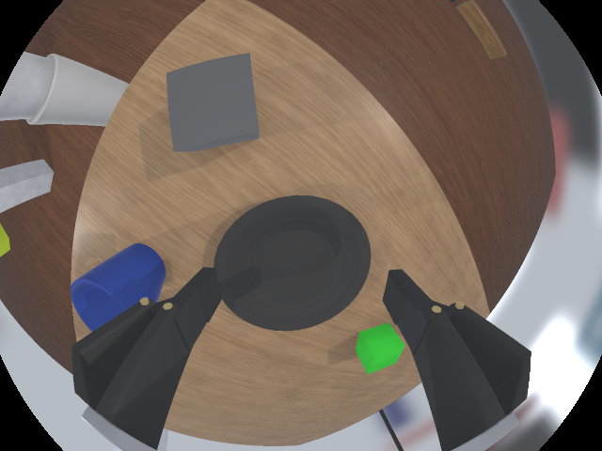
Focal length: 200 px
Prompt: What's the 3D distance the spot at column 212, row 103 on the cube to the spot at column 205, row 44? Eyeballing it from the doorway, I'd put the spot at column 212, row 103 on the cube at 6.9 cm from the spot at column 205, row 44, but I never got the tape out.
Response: 9.4 cm

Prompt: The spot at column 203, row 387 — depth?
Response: 26.3 cm

